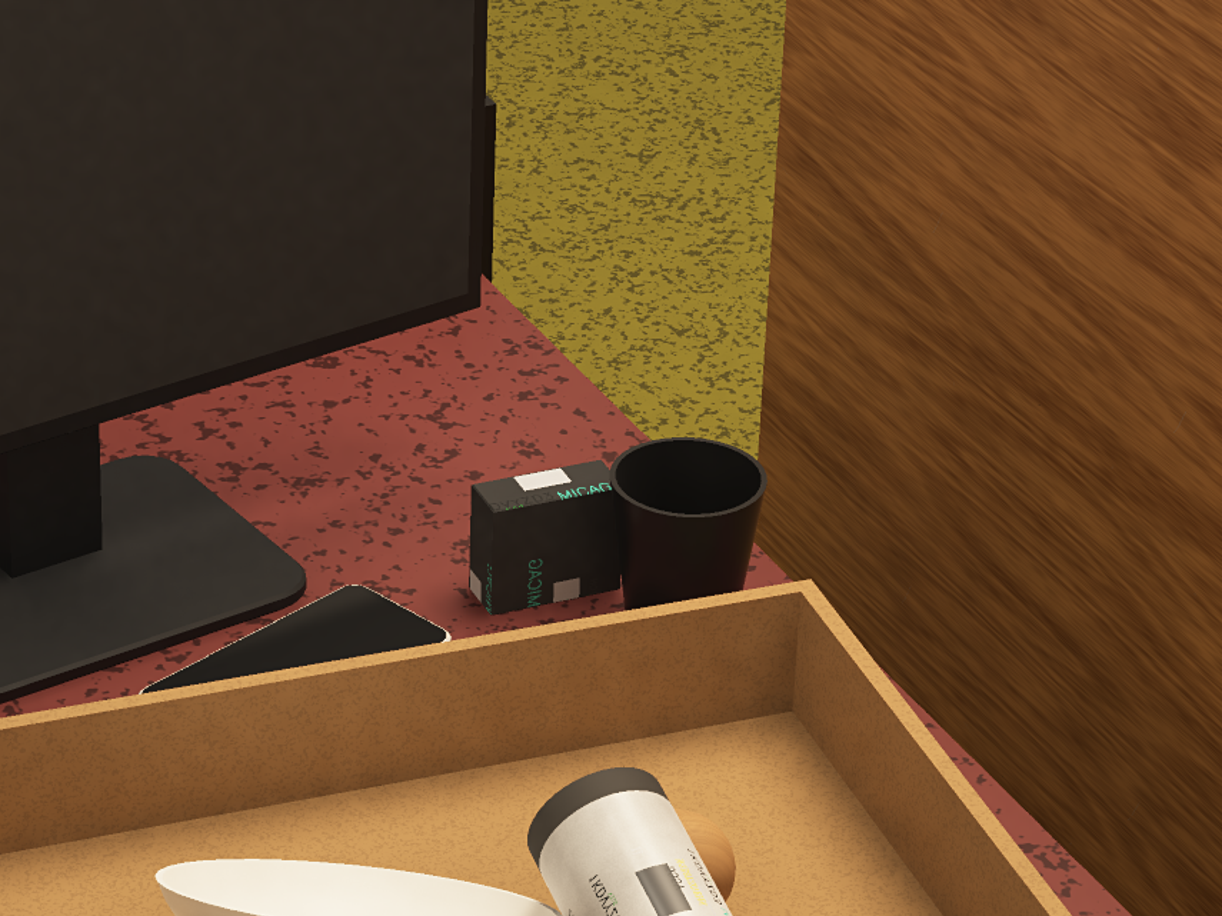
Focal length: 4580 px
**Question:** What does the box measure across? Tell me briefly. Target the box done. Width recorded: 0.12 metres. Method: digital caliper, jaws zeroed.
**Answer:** 0.12 metres wide.

